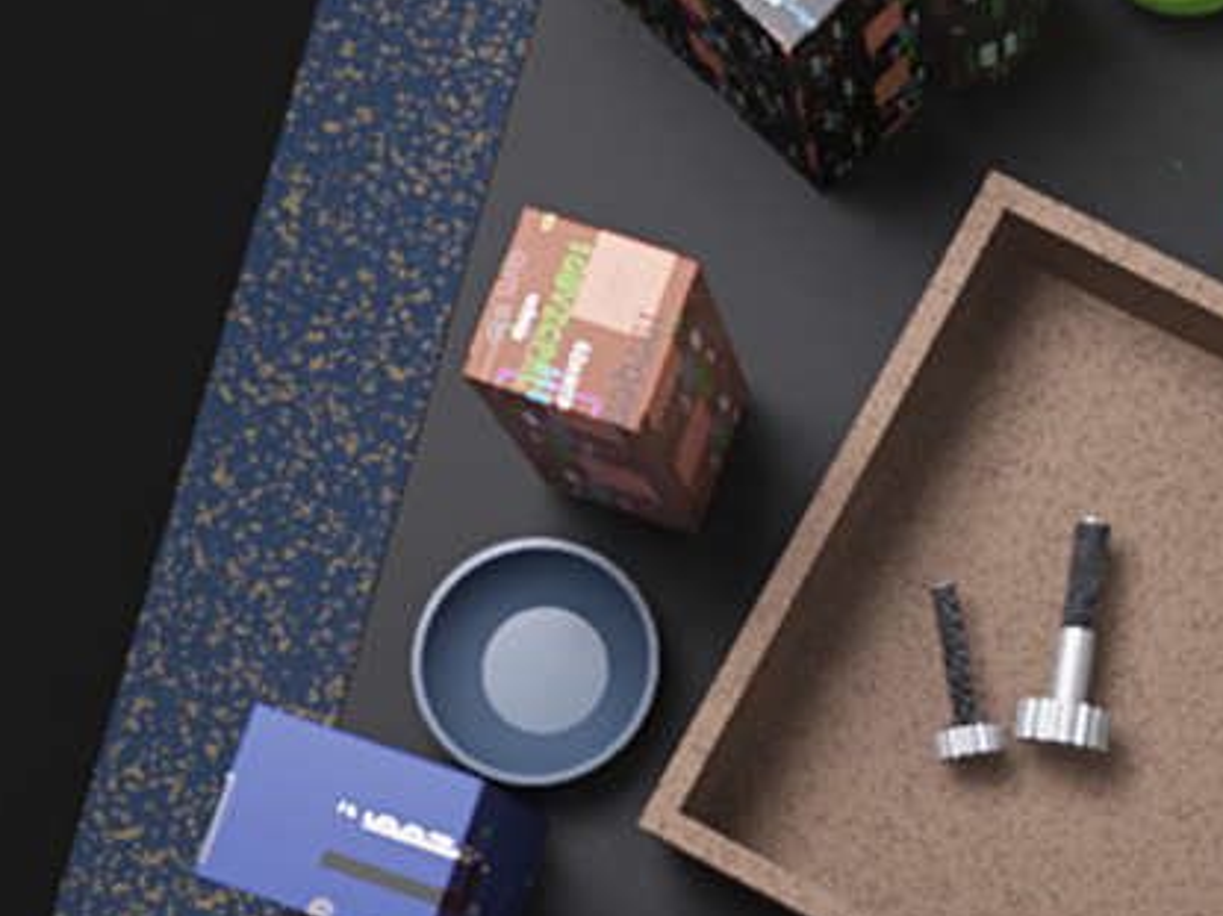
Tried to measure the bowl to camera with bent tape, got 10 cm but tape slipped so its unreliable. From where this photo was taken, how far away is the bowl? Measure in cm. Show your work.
True size: about 10.0 cm
Opposite edges: (414, 661), (655, 661)
Size in the image = 655 - 414 = 241 px
Focal length: about 3380 px
Distance = focal length * true size / size in the image = 3380 * 10.0 / 241 = 140.2 cm
